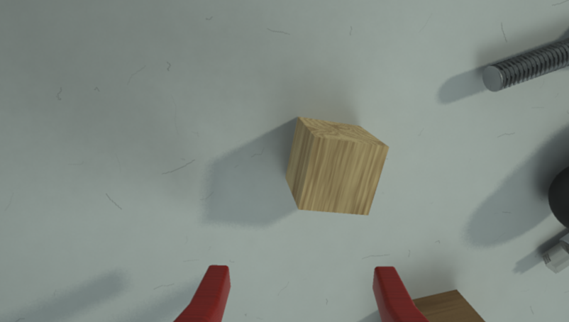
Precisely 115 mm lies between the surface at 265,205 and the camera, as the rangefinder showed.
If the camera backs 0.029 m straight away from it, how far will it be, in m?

0.144

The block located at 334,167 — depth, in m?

0.09

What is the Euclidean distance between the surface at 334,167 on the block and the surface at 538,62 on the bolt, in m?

0.072

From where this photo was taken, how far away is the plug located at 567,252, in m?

0.139

